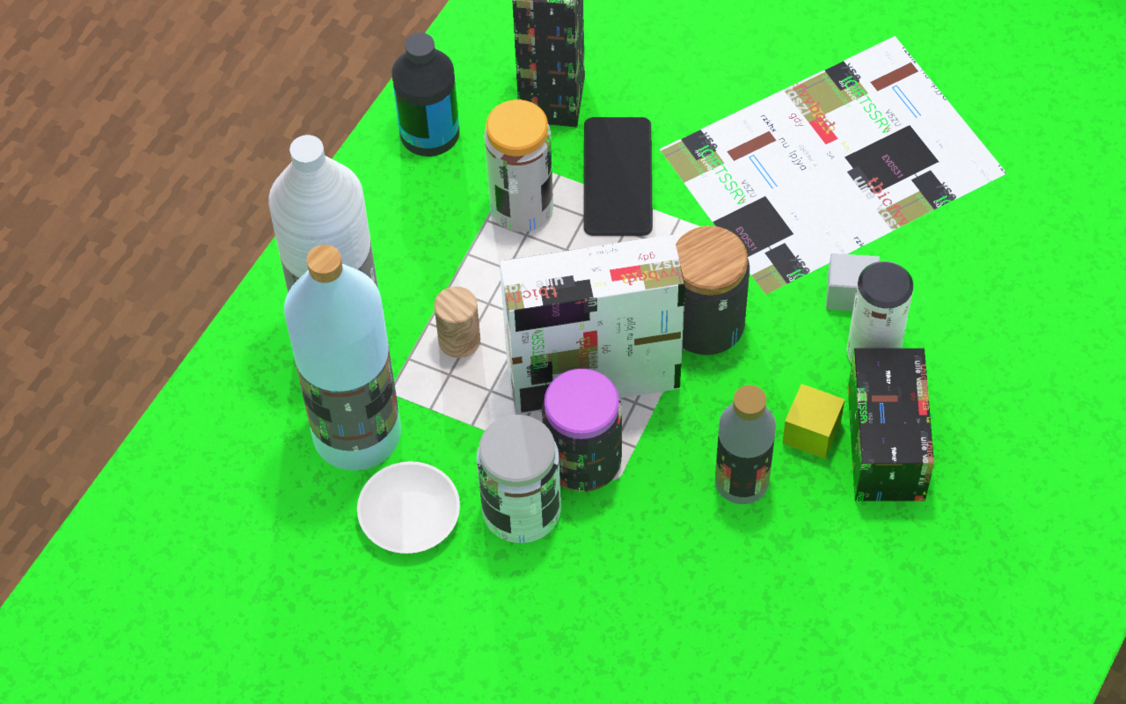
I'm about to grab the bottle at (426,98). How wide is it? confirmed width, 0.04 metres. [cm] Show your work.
Physical size ≈ 4.0 cm (from the question)
There's nothing to calculate: the width is 4.0 cm.
